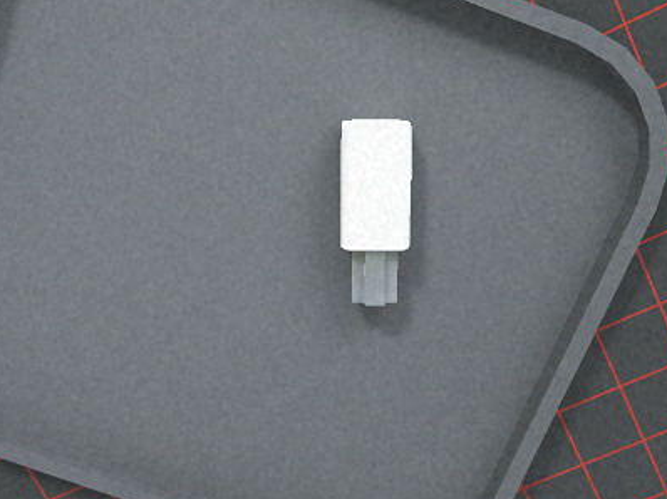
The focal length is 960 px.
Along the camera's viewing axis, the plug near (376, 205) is 24 centimetres out.
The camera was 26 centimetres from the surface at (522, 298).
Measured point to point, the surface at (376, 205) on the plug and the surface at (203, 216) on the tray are 5 centimetres apart.
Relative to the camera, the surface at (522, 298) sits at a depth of 26 centimetres.
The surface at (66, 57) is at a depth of 24 centimetres.
